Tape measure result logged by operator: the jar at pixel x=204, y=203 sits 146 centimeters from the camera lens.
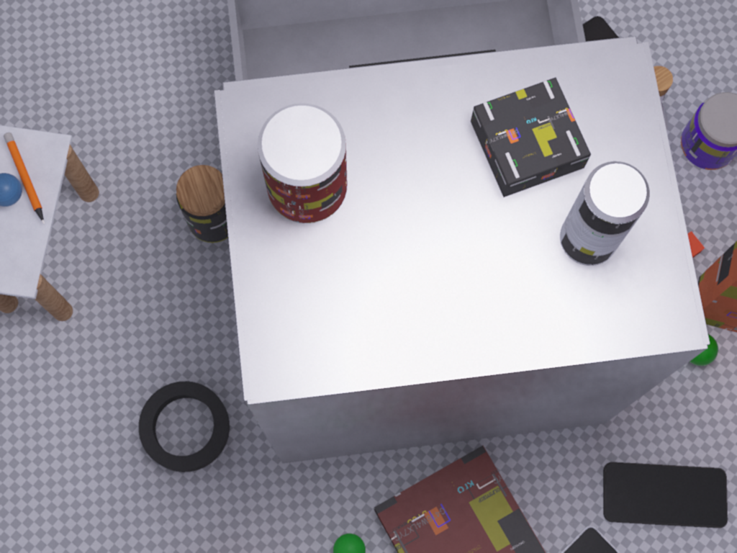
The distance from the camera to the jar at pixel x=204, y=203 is 146 centimeters.
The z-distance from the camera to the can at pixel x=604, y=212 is 96 centimeters.
